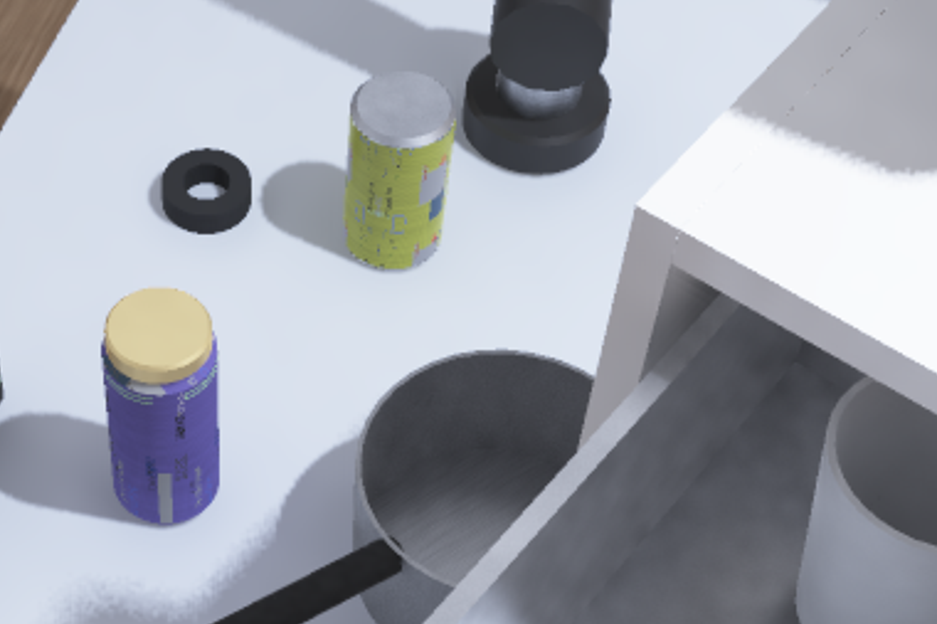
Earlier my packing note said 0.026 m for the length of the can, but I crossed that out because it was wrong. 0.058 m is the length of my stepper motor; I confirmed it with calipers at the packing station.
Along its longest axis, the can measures 0.129 m.
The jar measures 0.062 m across.
